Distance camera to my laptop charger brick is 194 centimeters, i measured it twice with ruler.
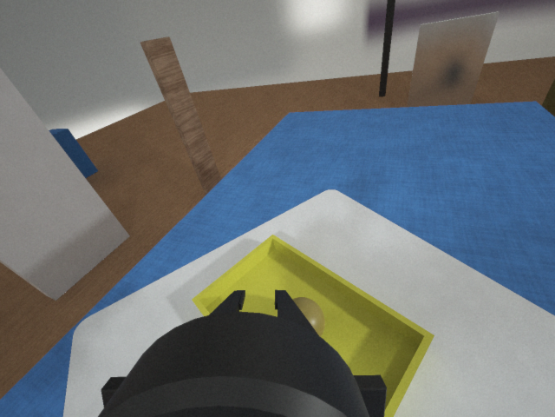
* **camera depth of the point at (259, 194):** 43 centimeters
